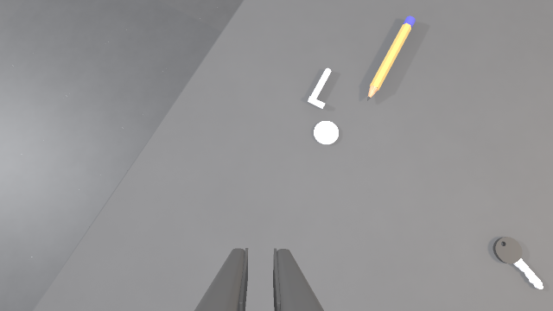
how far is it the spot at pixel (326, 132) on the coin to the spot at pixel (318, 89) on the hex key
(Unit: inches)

1.7

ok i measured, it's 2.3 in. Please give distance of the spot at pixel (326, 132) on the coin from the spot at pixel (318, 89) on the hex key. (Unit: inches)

2.3

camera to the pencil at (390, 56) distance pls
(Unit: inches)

18.4

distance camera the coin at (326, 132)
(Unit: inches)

17.8

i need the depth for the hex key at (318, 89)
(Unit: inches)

18.2

